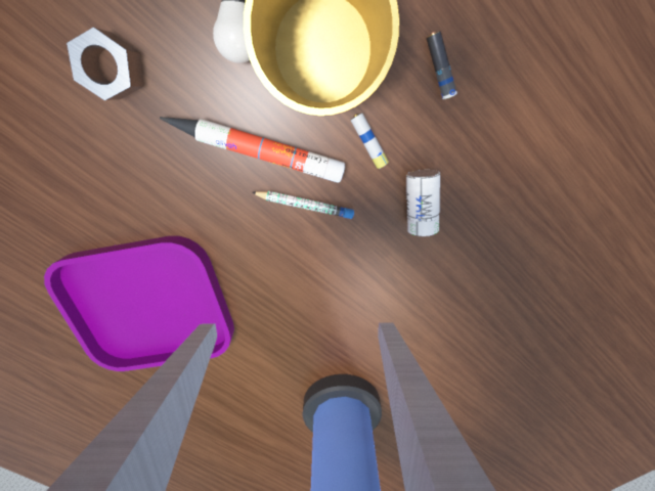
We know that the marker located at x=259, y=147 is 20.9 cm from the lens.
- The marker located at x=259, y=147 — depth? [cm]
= 20.9
